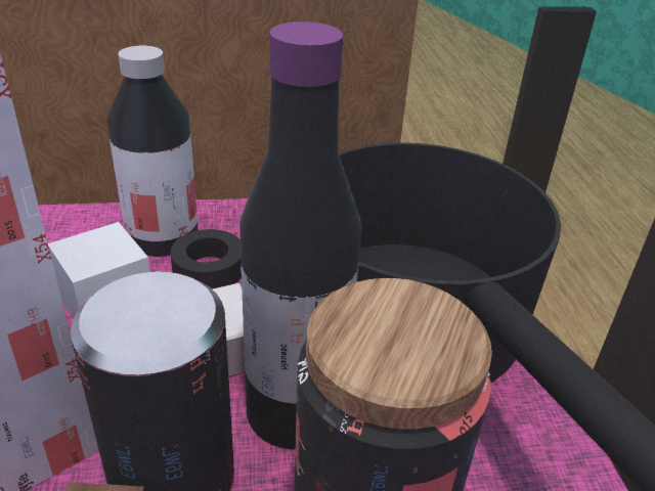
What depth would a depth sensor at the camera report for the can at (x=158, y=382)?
26.6 centimetres.
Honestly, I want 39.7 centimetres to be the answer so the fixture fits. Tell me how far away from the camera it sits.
26.6 centimetres.
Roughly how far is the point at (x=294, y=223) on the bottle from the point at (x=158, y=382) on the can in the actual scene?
8.9 centimetres.
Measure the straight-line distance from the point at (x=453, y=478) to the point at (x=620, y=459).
6.4 centimetres.
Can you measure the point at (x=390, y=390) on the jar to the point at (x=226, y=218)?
36.5 centimetres.
